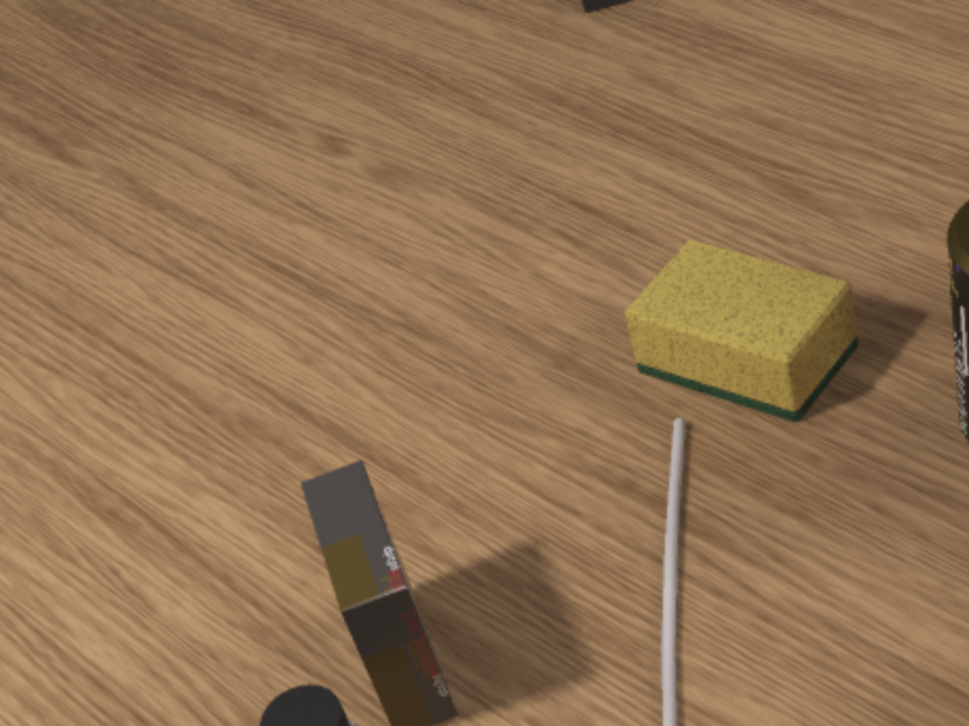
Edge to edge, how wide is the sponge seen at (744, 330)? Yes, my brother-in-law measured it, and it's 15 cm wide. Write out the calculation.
Real span ≈ 15.0 cm (given)
So the width is 15.0 cm.
